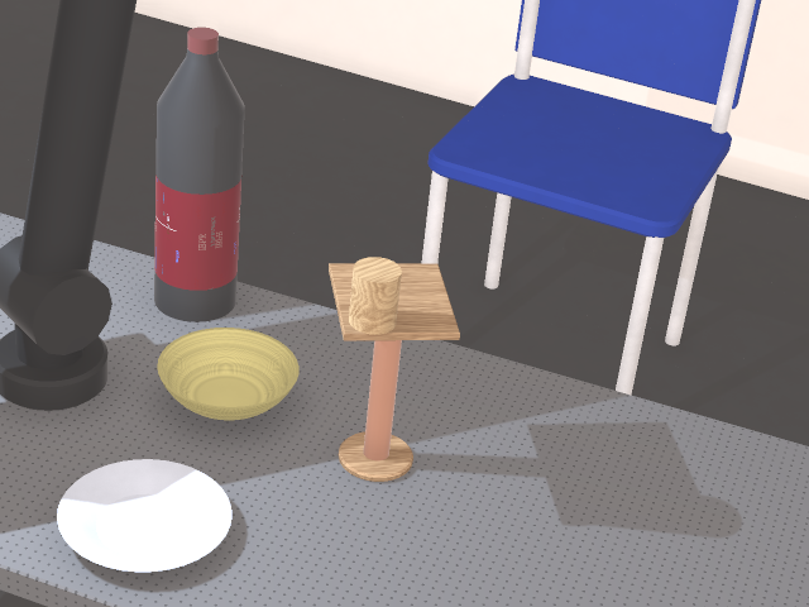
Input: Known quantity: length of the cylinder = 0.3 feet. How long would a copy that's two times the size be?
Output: That comes to 0.6 feet.
